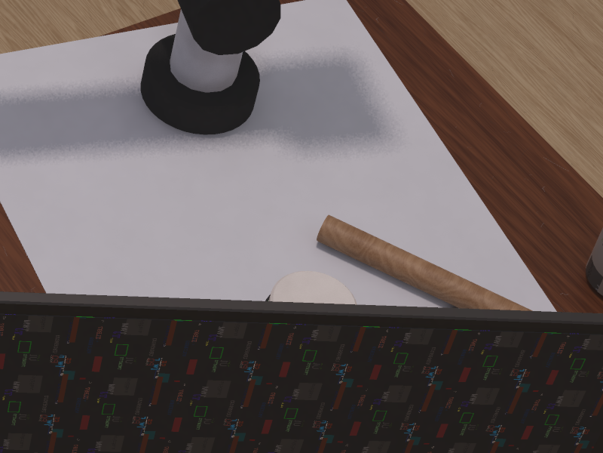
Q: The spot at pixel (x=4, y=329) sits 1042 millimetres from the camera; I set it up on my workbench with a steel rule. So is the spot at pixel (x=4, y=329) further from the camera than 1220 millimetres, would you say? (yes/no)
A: No.
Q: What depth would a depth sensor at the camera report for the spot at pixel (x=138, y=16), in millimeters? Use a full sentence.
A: The spot at pixel (x=138, y=16) is at a depth of 2972 millimetres.
